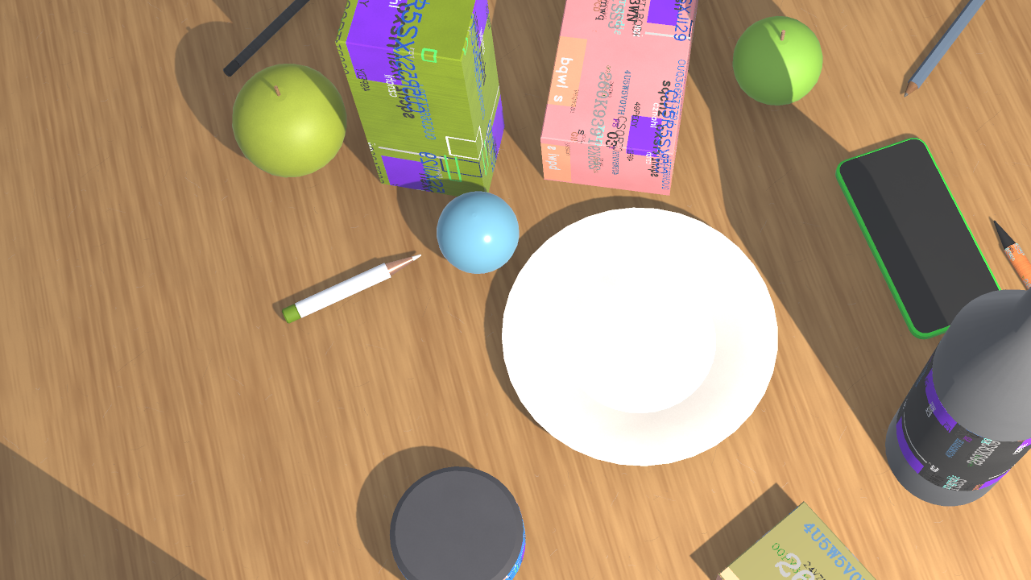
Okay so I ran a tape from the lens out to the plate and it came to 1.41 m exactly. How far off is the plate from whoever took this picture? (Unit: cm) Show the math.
Depth = 141.0 cm (your figure)
No estimate is needed, so the answer is 141.0 cm.
